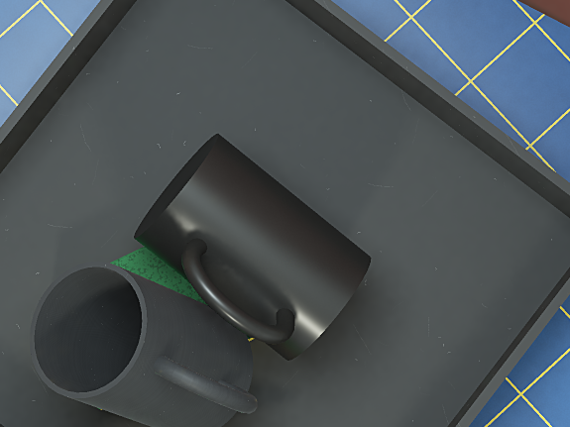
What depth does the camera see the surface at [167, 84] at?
about 1.54 meters
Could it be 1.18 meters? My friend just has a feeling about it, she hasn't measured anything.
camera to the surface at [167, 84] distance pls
about 1.54 meters
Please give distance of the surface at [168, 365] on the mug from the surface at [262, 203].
about 0.11 meters
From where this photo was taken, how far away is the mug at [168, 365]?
about 1.37 meters
